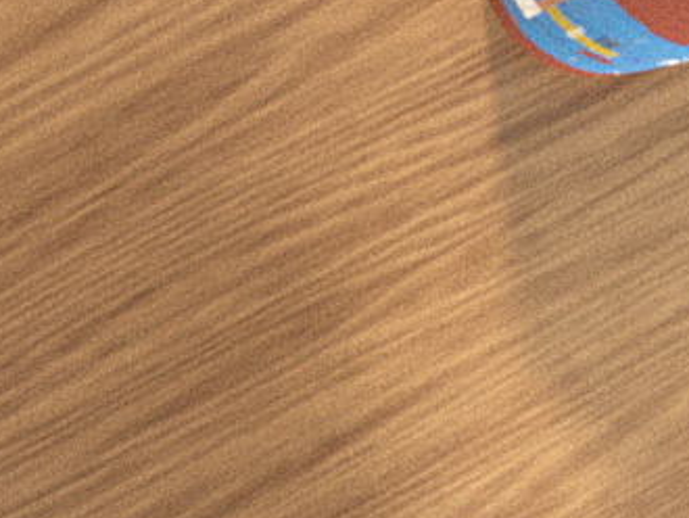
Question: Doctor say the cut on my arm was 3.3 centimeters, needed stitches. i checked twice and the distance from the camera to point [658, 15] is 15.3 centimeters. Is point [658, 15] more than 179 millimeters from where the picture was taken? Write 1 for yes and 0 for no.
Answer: 0

